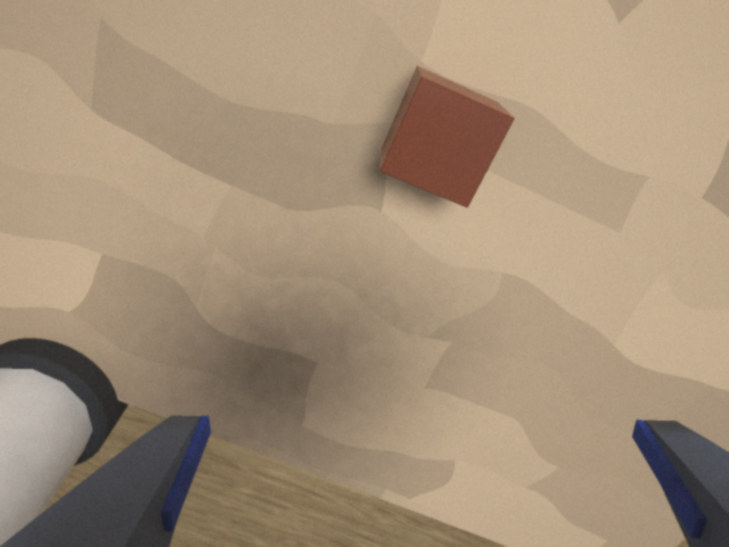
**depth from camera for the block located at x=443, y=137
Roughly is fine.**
24 cm

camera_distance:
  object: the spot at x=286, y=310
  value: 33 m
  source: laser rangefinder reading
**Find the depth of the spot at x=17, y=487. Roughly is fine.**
28 cm

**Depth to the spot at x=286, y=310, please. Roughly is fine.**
It looks closer to 33 cm, so I'd double-check that 33 m.

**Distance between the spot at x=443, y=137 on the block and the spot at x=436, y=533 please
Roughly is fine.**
160 cm

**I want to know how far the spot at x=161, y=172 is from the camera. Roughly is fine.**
30 cm

